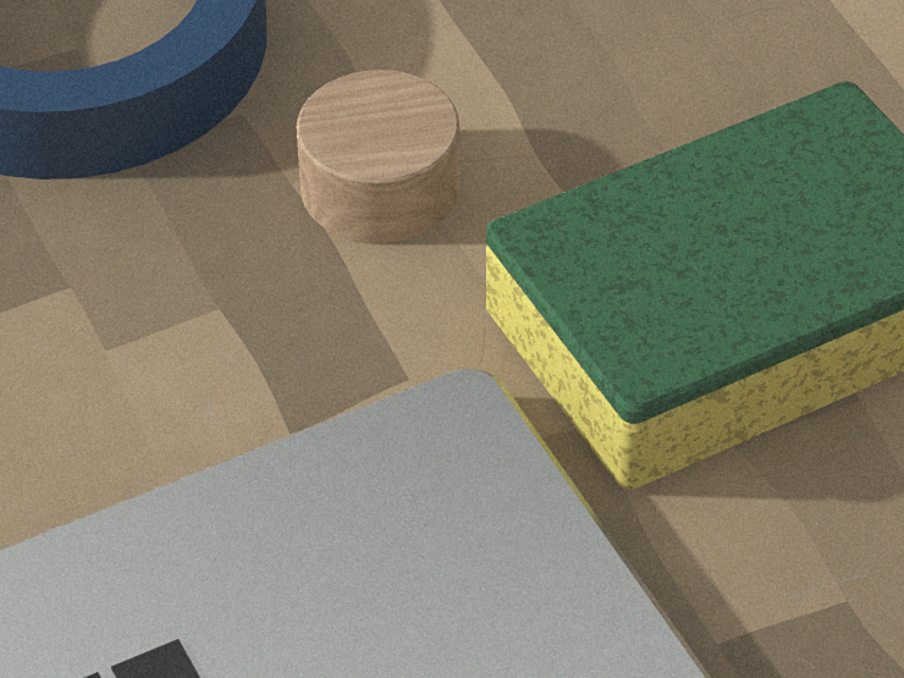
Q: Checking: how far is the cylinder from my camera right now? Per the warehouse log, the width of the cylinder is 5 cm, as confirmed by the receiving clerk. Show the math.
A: True size ≈ 5.0 cm (given)
Endpoints: (299, 158), (459, 153)
Size in the image = √((459 − 299)² + (158 − 153)²) = 160 px
Focal length ≈ 2990 px
Distance = focal length × true size / size in the image = 2990 × 5.0 / 160 = 93.4 cm
